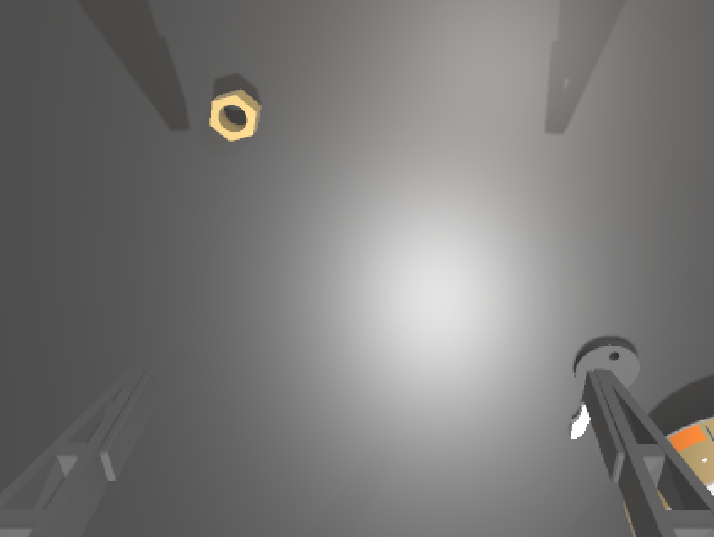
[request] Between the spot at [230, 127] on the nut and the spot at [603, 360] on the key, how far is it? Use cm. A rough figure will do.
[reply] Looks like 16 cm.
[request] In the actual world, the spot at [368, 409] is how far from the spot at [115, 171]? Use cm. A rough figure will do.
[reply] It comes to 13 cm.
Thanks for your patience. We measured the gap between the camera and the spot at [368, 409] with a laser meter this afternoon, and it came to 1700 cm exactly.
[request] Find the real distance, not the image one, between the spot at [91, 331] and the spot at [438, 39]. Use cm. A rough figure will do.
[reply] About 16 cm apart.
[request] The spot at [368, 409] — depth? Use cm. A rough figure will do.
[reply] 1700 cm can't be right. It looks like about 25 cm.
